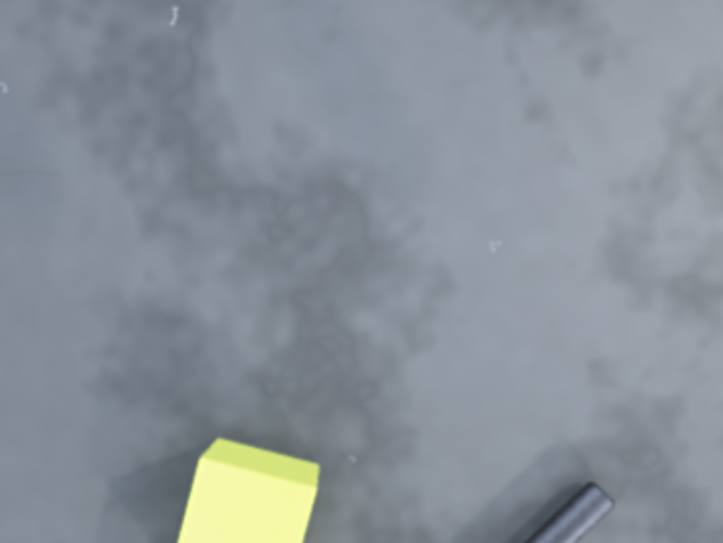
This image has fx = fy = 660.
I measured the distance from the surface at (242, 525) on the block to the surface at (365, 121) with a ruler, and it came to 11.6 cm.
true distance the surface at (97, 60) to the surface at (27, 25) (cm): 2
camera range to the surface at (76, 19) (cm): 19.6
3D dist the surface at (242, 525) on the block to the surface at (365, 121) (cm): 11.6
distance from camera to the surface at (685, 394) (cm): 19.6
